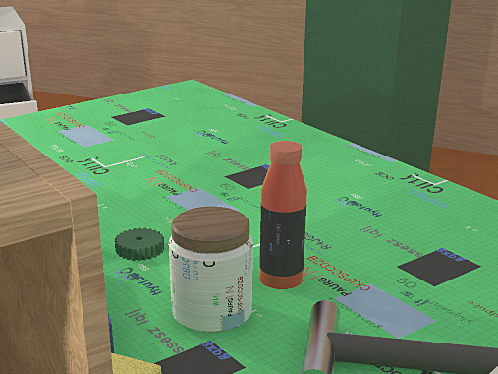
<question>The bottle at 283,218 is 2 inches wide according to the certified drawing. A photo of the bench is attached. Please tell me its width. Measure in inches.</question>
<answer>It's 2 inches, as stated.</answer>
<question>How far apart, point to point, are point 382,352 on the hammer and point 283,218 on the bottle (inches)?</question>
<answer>I get 7.8 inches.</answer>
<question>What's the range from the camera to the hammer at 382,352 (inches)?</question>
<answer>It's 31.7 inches away.</answer>
